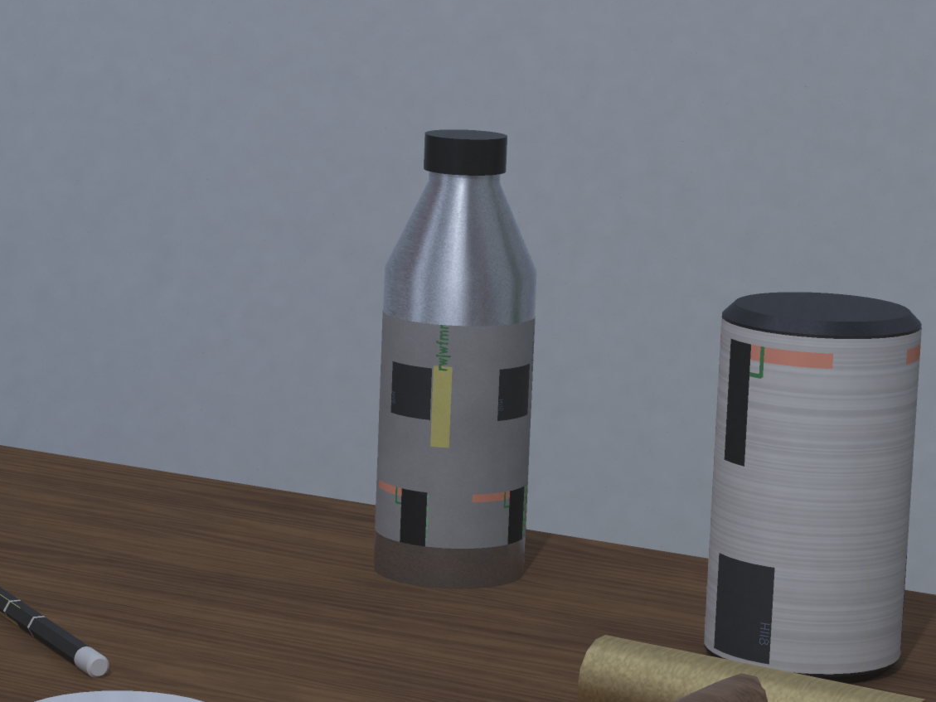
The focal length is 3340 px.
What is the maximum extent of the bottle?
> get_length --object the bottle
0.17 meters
0.17 meters
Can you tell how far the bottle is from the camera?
Approx. 1.225 meters
